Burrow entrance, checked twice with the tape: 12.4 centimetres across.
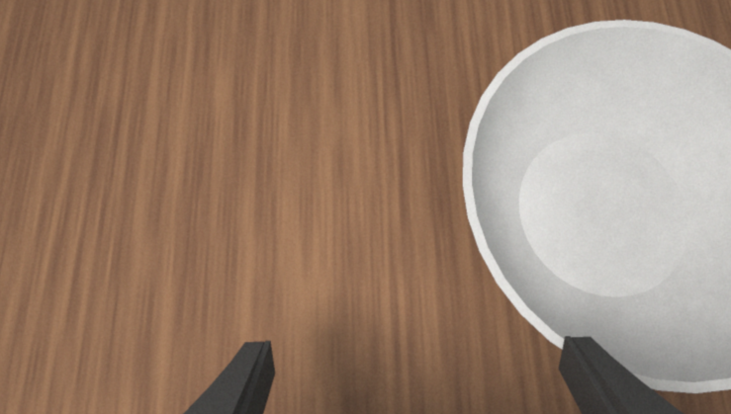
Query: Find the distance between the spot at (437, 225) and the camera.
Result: Roughly 17.6 centimetres.
